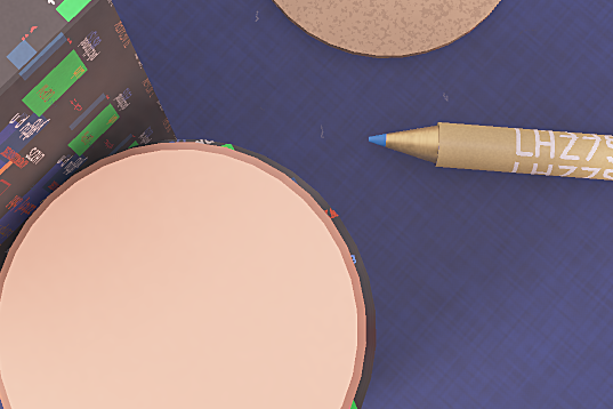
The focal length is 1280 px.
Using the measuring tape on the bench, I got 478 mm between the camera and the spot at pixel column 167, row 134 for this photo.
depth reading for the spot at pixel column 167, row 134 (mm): 478
